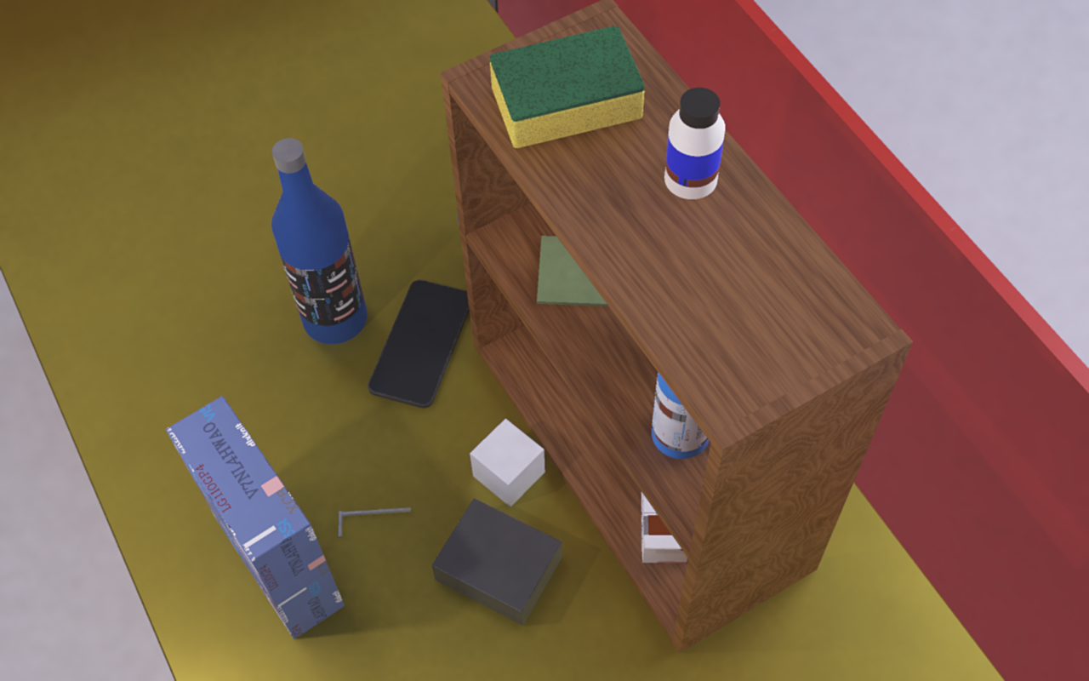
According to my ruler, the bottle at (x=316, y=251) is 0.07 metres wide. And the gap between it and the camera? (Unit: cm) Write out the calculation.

Real size = 7.0 cm (as stated)
Edges: (279, 251), (347, 230)
Size in pixels = √((347 − 279)² + (251 − 230)²) = 71 px
Focal length ≈ 1330 px
Distance = focal length × real size / size in pixels = 1330 × 7.0 / 71 = 131.1 cm
